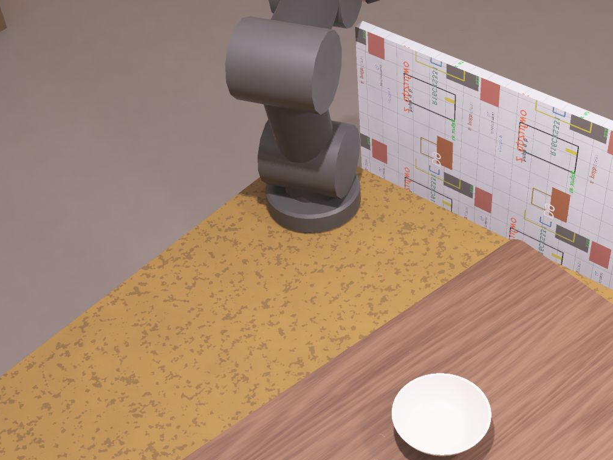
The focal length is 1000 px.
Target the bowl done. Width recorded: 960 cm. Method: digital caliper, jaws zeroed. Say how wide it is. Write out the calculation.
960 cm can't be right, so I'll go by the picture.
Depth ≈ 116.6 cm
Edge pixels: (392, 410), (490, 419)
Span in pixels = √((490 − 392)² + (419 − 410)²) = 98 px
Physical span = depth × span in pixels ÷ focal length = 116.6 × 98 ÷ 1000 = 11.4 cm
